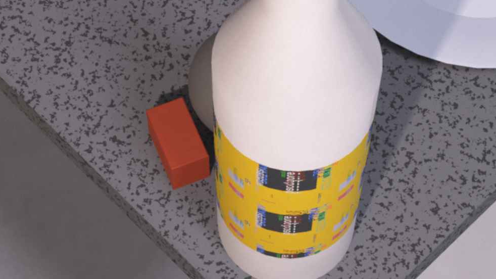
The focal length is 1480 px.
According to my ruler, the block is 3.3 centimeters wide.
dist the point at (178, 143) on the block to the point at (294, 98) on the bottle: 25.4 centimeters.
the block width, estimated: 3.3 centimeters.
